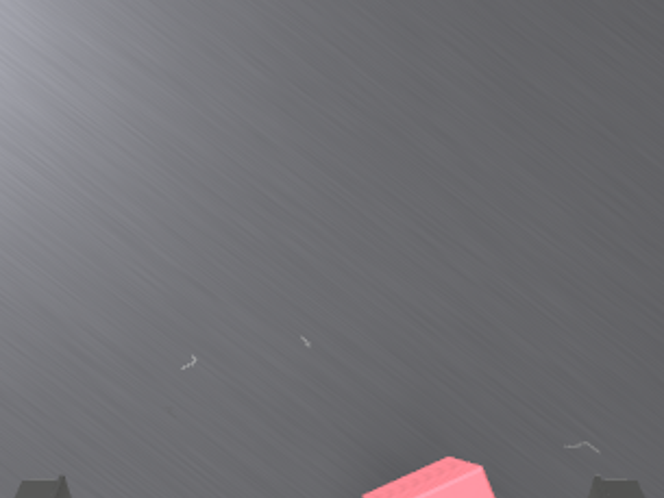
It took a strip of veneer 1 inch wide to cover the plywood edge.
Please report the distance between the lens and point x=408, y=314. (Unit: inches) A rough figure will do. 7 inches
